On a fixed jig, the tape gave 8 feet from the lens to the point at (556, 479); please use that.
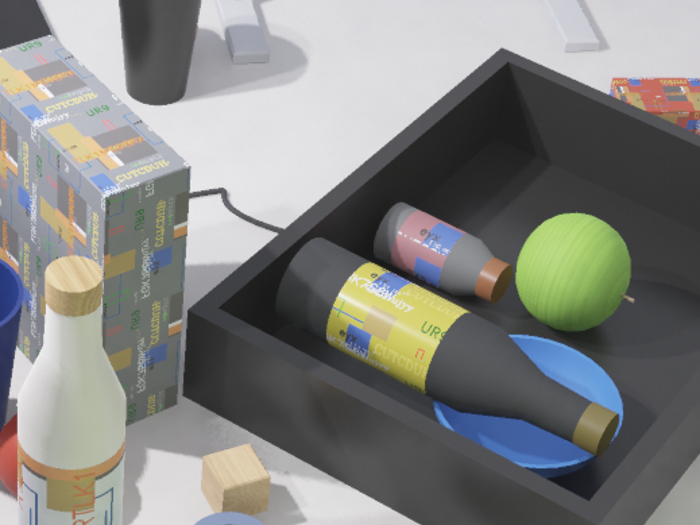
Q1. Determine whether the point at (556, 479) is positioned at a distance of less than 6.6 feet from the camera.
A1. No

